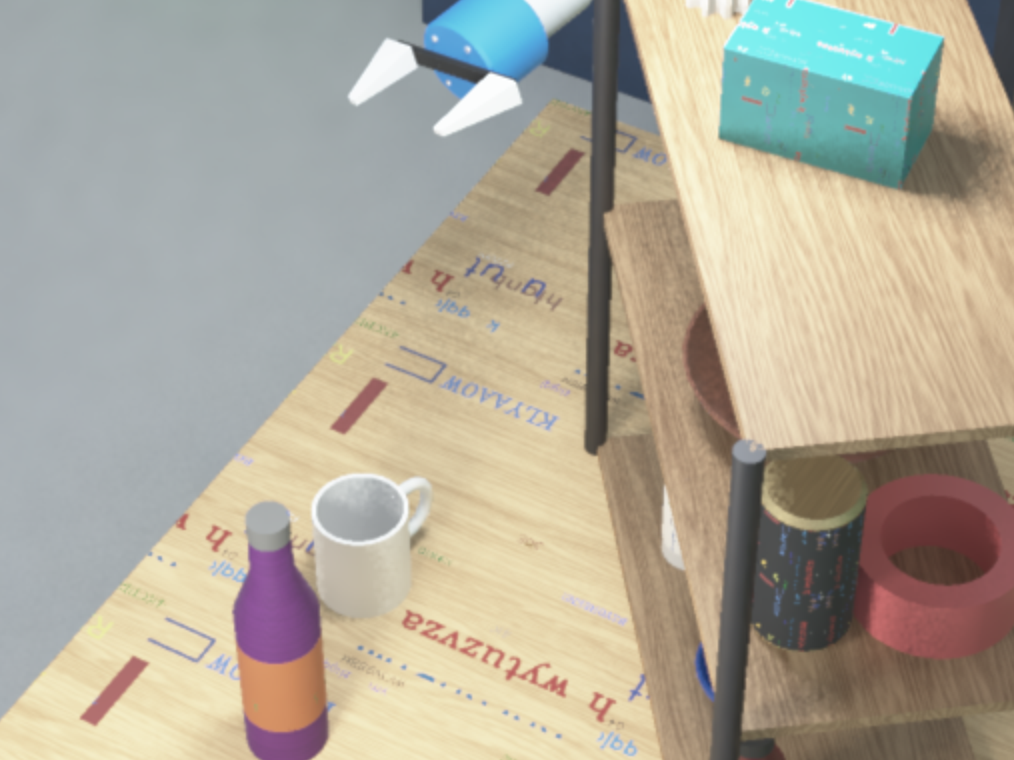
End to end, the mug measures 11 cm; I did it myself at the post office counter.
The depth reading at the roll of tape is 174 cm.
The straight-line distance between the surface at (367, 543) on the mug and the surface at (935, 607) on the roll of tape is 52 cm.
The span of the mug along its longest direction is 11 cm.
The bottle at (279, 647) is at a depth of 194 cm.
